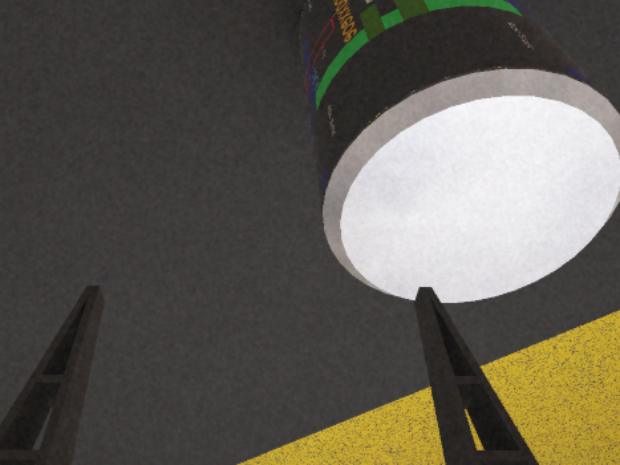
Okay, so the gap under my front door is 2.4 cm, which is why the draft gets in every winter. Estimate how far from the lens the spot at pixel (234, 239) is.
29.4 cm

